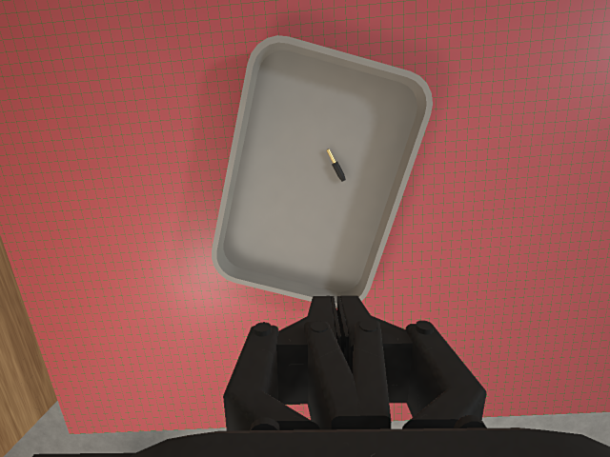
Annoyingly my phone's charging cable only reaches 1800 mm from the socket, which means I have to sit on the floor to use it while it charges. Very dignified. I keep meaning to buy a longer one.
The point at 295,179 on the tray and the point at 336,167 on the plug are 52 mm apart.
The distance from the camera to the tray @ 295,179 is 400 mm.
